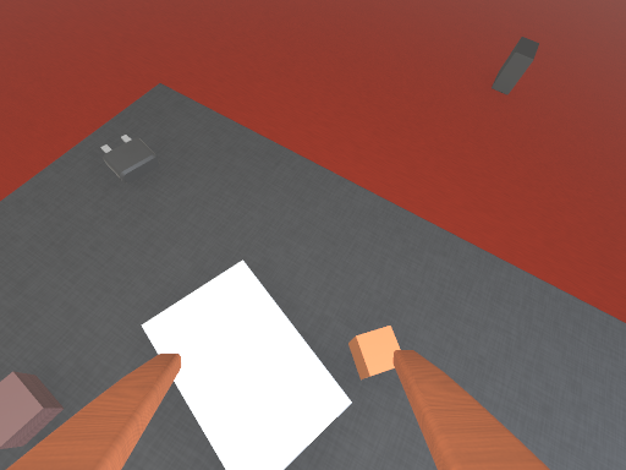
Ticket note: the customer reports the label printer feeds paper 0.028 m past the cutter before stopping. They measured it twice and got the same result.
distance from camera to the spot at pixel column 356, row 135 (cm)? 157 centimetres.
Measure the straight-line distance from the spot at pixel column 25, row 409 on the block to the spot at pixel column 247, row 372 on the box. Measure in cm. 14.4 centimetres.
